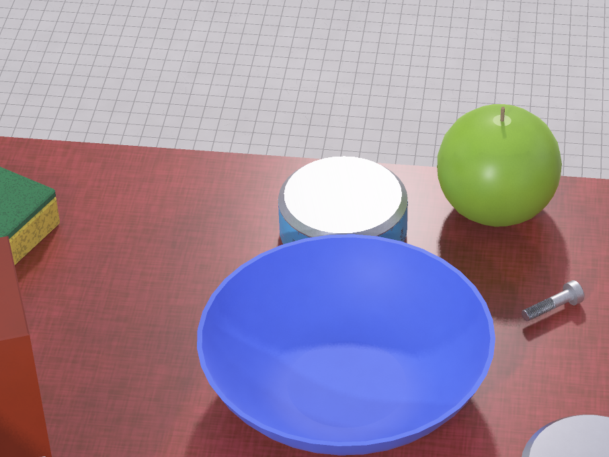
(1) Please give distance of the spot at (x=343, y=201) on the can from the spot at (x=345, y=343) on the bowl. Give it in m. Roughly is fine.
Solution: Around 0.1 m.
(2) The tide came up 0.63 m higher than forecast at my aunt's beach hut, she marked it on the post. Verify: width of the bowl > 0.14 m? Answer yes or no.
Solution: Yes.
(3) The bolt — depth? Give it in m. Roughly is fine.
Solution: Around 1.15 m.
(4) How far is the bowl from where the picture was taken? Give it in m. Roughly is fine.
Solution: Around 1.13 m.
